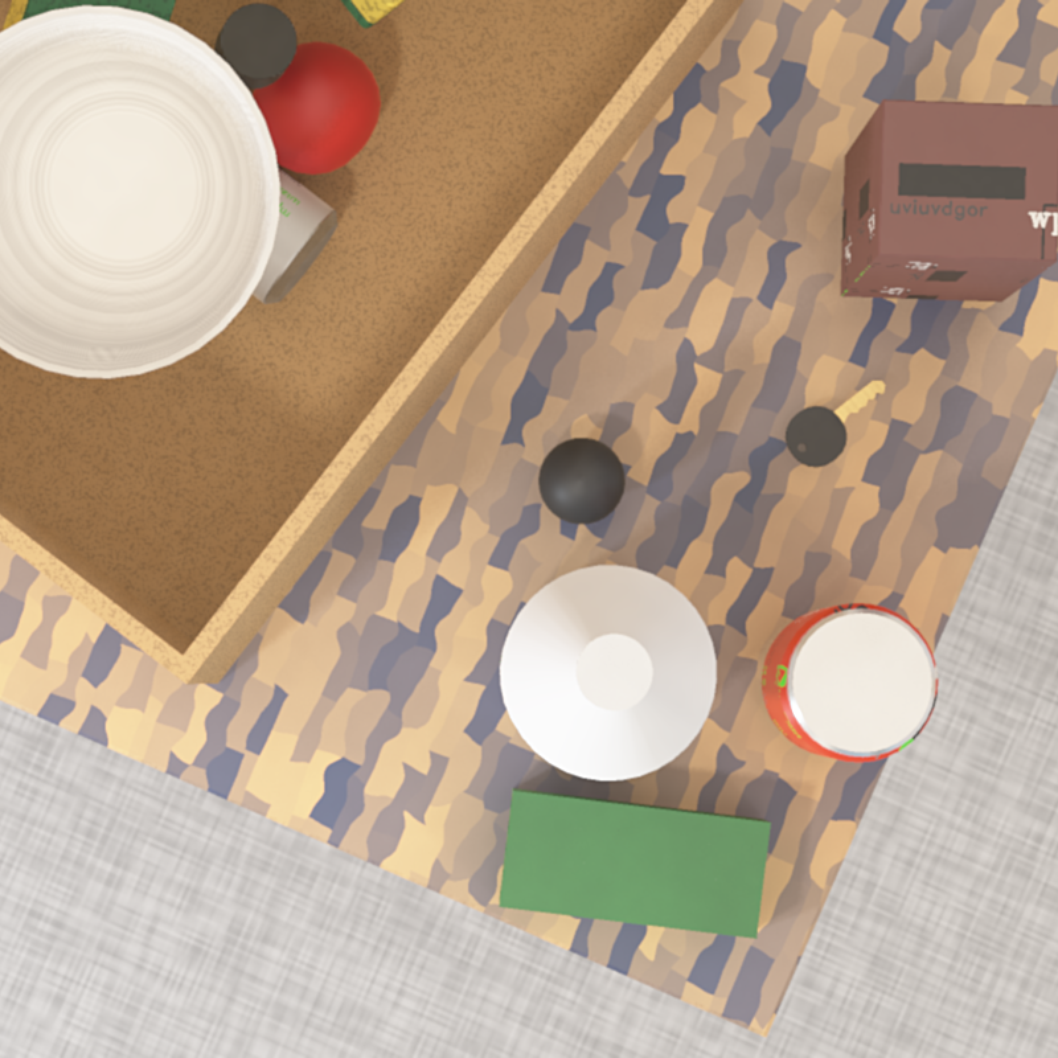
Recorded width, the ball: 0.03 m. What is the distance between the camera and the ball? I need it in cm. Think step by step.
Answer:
Actual size = 3.0 cm (from the question)
Edges: (538, 481), (624, 481)
Apparent size = 624 - 538 = 86 px
Focal length ≈ 4560 px
Depth = focal length * actual size / apparent size = 4560 * 3.0 / 86 = 159.1 cm
